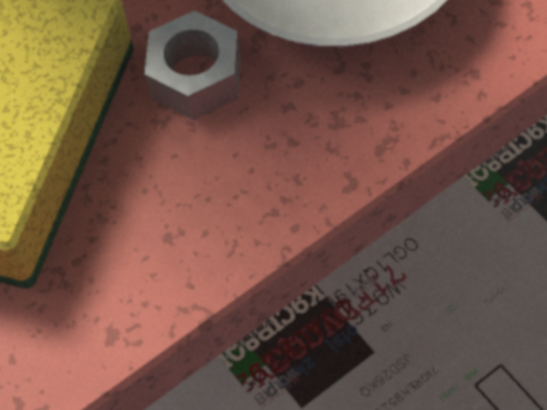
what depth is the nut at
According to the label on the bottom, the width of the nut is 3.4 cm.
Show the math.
Physical size ≈ 3.4 cm (as stated)
Edge pixels: (145, 65), (240, 65)
Size in pixels = 240 - 145 = 95 px
Focal length ≈ 1390 px
Distance from the camera = focal length × physical size / size in pixels = 1390 × 3.4 / 95 = 49.7 cm
